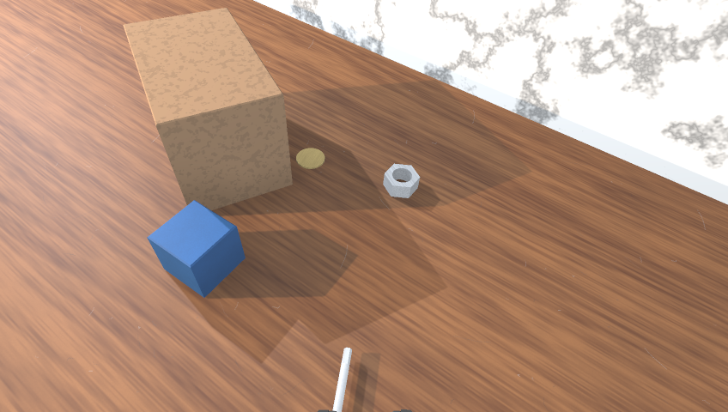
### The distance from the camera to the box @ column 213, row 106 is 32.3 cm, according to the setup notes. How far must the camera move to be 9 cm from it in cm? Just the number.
23.3

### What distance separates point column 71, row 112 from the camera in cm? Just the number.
46.8

